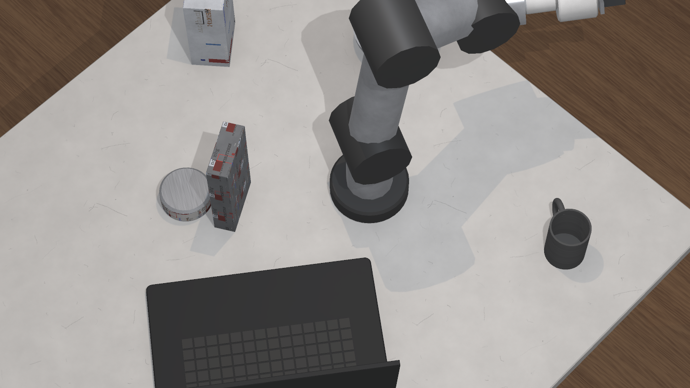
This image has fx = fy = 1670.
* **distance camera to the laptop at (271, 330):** 261 cm
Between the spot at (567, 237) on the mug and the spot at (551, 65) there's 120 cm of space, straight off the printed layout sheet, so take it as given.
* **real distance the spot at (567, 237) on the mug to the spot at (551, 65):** 120 cm
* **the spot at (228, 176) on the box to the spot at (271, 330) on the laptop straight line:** 23 cm
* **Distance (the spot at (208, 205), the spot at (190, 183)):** 4 cm
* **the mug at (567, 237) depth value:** 247 cm
